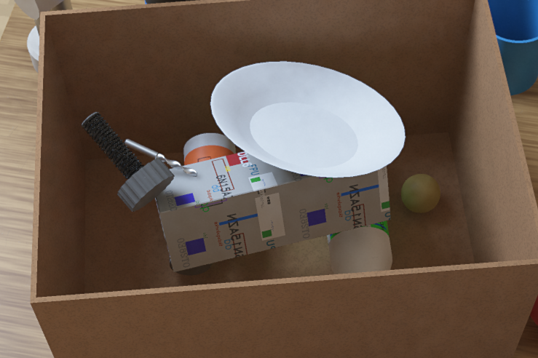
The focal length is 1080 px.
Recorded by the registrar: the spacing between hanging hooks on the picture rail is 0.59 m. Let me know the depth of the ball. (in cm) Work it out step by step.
Real size ≈ 3.8 cm
Opposite edges: (401, 193), (440, 193)
Size in pixels = 440 - 401 = 39 px
Distance from the camera = focal length * real size / size in pixels = 1080 * 3.8 / 39 = 105.2 cm
